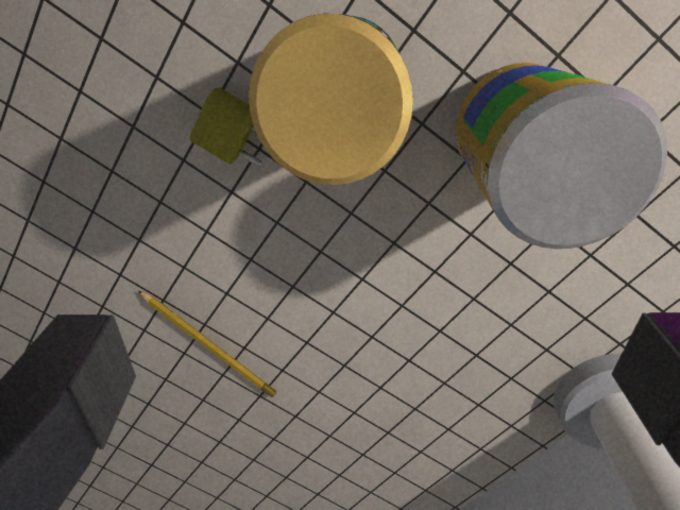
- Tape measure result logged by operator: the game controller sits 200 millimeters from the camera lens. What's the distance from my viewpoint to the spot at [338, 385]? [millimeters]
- about 407 millimeters
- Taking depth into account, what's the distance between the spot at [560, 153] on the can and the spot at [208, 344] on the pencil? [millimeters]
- about 308 millimeters
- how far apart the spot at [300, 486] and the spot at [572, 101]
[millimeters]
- about 438 millimeters
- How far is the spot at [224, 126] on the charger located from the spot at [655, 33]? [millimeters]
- about 260 millimeters
